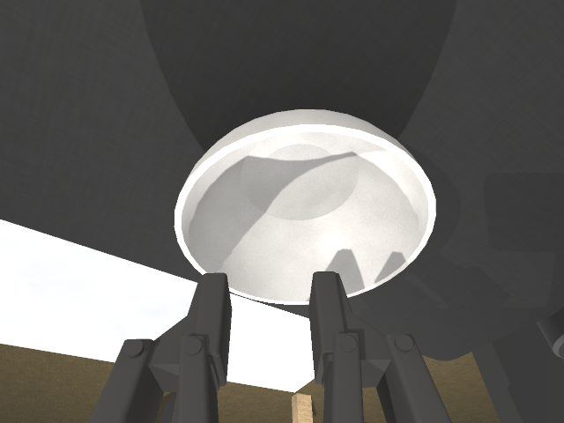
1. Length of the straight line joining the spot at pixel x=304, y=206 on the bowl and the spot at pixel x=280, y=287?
4.8 centimeters
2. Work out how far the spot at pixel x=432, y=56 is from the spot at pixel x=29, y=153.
19.8 centimeters
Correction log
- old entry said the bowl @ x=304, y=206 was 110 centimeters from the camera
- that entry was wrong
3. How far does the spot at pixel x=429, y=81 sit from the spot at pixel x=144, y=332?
29.2 centimeters
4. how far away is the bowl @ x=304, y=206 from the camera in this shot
21 centimeters
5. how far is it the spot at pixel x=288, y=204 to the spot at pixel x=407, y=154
8.6 centimeters
